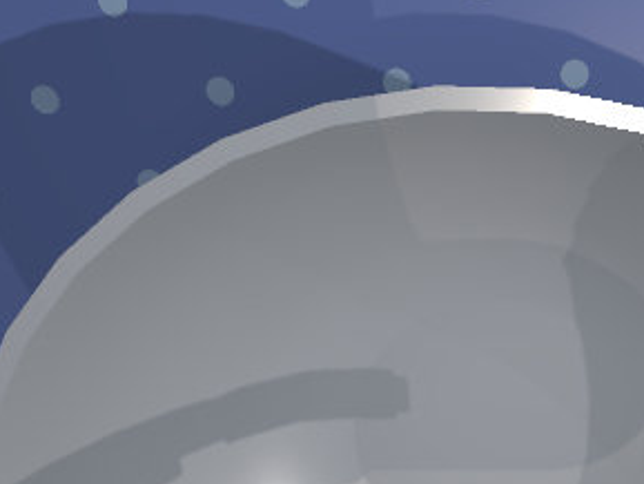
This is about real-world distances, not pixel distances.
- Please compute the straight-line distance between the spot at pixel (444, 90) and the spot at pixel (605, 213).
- 5.4 centimetres
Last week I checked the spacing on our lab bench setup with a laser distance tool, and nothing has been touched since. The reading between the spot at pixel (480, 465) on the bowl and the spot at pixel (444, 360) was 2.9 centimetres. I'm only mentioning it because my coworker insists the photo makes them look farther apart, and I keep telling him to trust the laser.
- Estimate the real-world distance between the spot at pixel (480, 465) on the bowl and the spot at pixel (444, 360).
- 2.9 centimetres
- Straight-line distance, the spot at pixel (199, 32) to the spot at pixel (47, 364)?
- 7.5 centimetres
